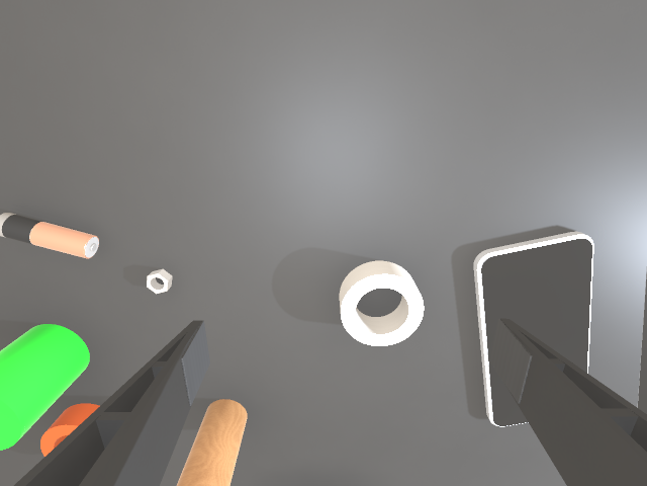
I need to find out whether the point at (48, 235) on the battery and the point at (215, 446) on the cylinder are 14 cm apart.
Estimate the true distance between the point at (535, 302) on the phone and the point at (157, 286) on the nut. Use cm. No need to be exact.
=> 24
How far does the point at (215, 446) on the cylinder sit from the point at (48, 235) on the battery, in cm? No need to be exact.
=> 16
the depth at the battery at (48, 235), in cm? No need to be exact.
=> 20
